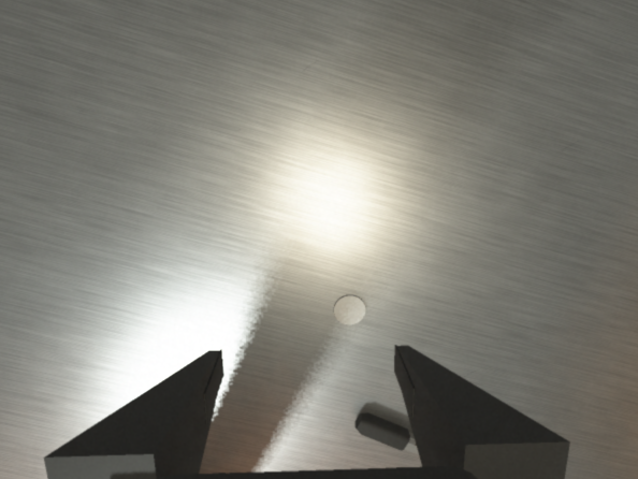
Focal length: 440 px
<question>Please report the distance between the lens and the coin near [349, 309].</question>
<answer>Around 31.1 centimetres.</answer>
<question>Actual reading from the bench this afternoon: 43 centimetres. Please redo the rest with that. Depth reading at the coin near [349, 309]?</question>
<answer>From what you told me, 43 centimetres.</answer>
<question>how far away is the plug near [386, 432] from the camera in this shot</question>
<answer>45.4 centimetres.</answer>
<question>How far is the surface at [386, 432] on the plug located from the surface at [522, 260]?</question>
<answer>22.3 centimetres</answer>
